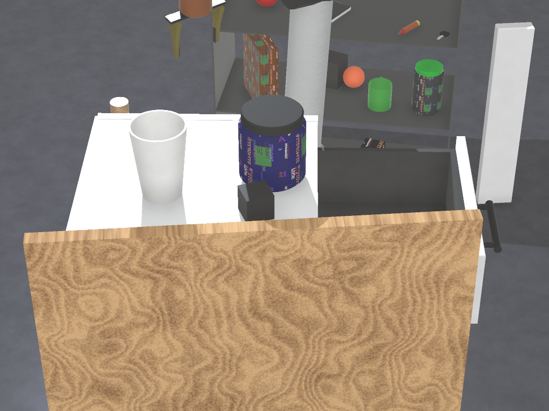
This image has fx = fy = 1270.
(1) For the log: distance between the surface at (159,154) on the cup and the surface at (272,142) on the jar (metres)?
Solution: 0.14 m
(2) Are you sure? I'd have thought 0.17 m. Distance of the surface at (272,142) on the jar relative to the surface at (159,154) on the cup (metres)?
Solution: 0.14 m
